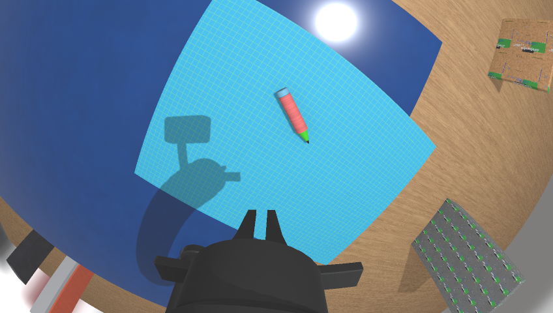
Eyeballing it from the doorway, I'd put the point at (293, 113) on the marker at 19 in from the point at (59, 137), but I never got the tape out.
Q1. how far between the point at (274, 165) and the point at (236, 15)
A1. Roughly 9.9 in.

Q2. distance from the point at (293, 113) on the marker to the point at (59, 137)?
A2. ~21.3 in

